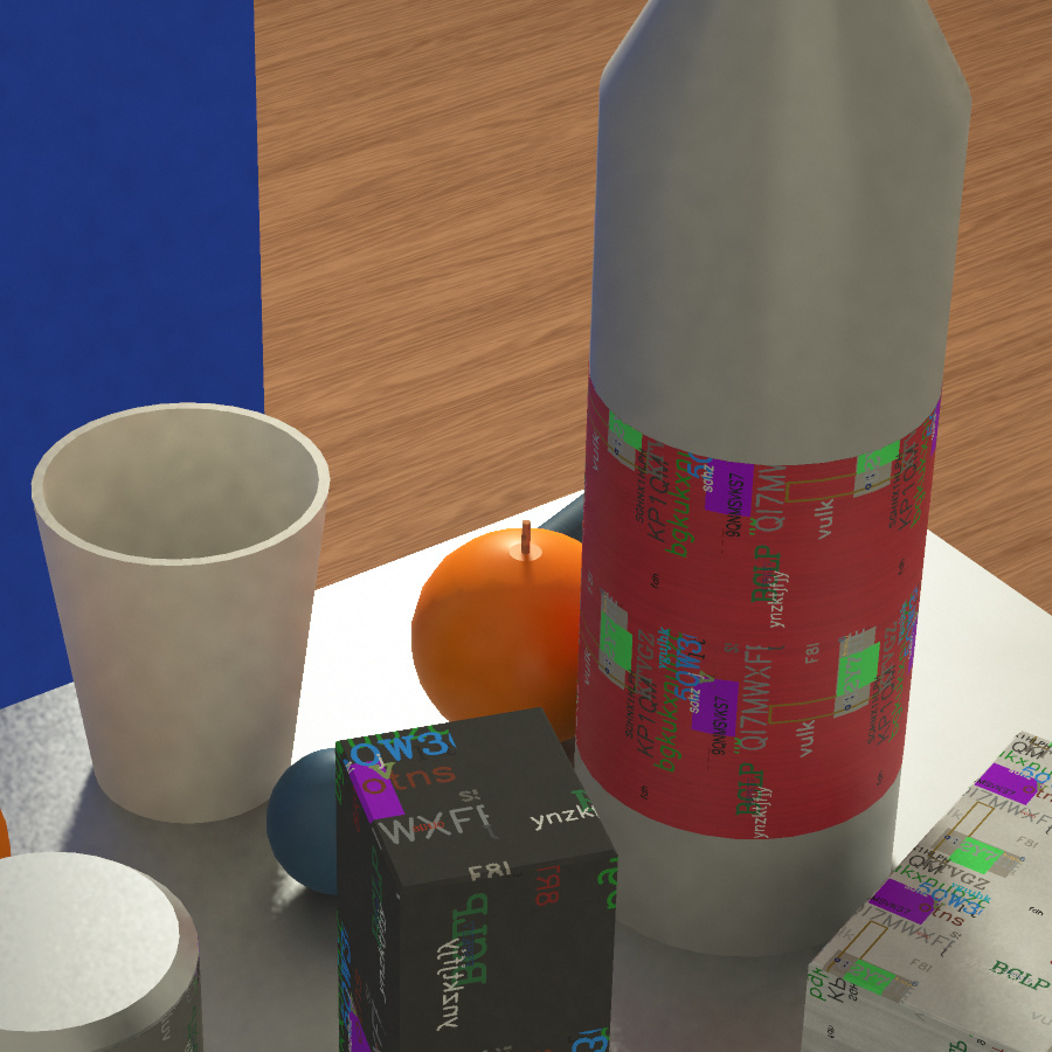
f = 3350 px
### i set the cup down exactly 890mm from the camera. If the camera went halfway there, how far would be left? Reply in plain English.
It works out to 445mm.

